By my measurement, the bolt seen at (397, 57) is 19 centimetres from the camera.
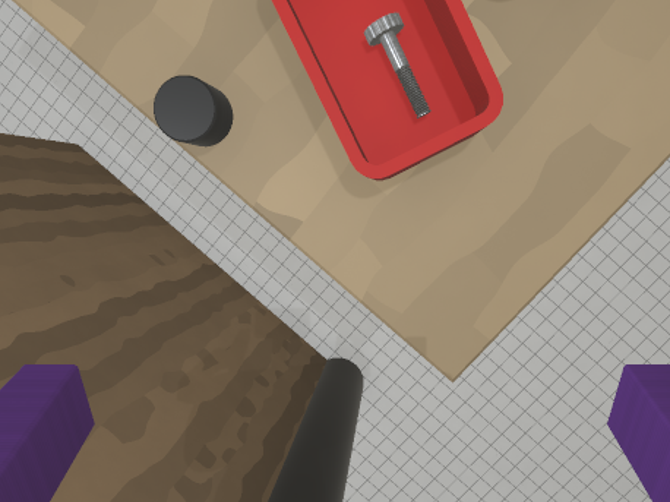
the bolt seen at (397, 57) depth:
19 centimetres
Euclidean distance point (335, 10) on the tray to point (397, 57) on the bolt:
3.1 centimetres
